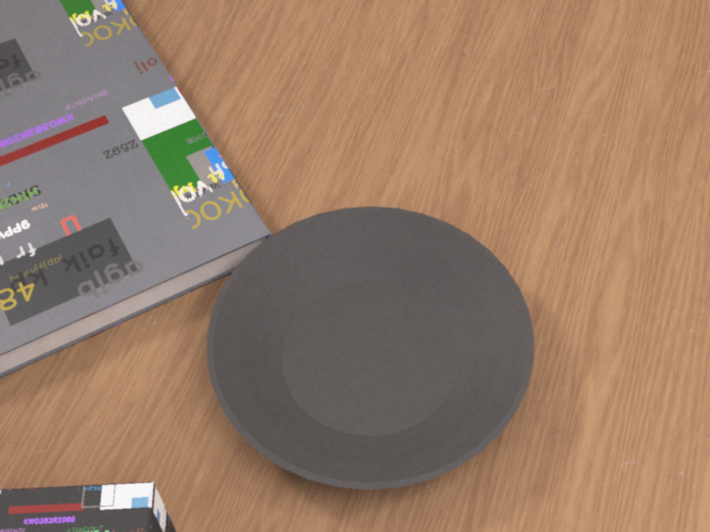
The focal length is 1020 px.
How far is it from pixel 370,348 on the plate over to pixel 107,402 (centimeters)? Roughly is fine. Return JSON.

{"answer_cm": 12}

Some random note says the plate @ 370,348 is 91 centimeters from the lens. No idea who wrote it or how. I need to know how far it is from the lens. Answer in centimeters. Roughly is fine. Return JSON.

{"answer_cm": 48}

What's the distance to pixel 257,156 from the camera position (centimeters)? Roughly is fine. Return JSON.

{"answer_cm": 55}

